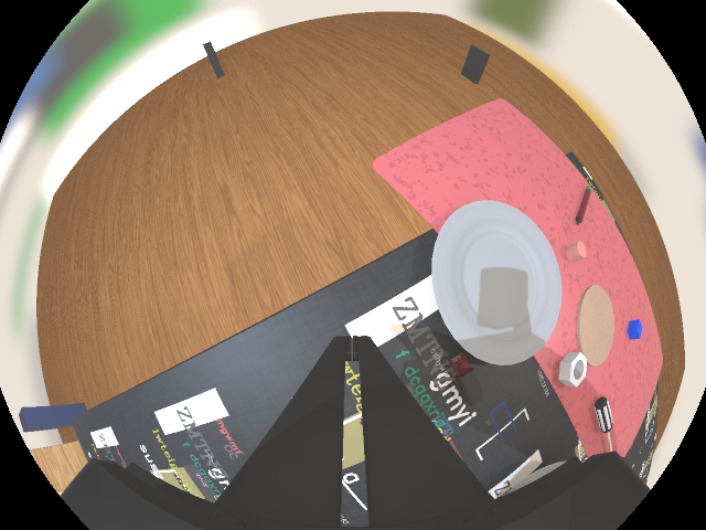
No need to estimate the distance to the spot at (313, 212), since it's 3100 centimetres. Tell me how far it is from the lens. That 3100 centimetres doesn't fit this picture. I'd estimate 117.7 centimetres.
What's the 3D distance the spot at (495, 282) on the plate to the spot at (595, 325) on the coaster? approx. 17.2 centimetres
